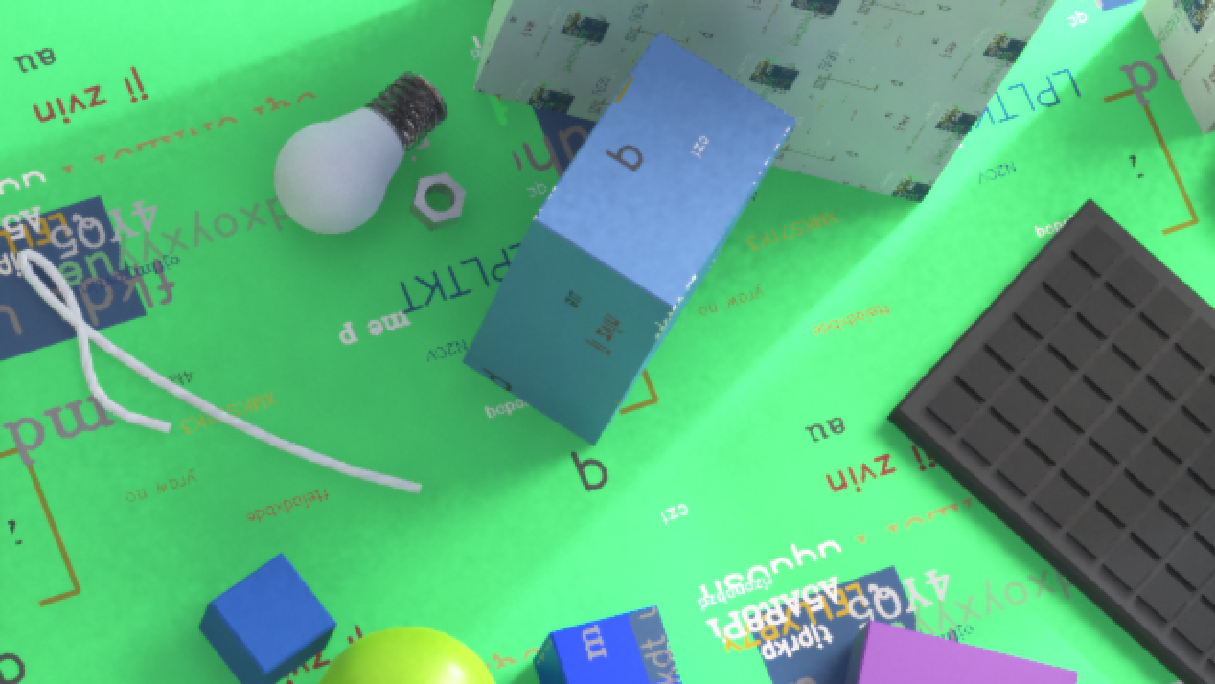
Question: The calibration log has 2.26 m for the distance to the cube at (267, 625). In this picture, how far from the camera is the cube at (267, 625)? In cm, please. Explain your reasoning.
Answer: Depth ≈ 226.0 cm (given)
Answer: 226.0 cm
